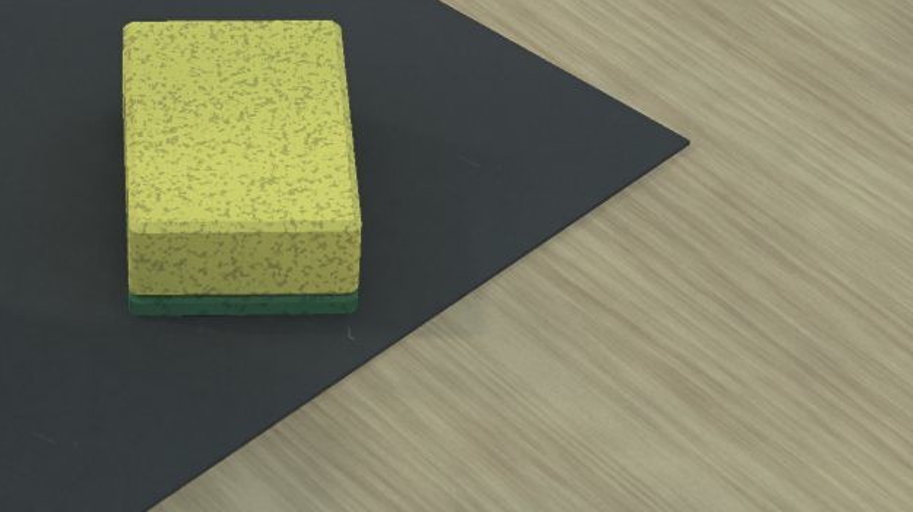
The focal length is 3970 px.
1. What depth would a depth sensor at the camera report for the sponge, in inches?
39.9 inches
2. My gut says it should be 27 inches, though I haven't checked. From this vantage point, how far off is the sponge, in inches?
39.9 inches
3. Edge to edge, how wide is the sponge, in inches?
2.3 inches
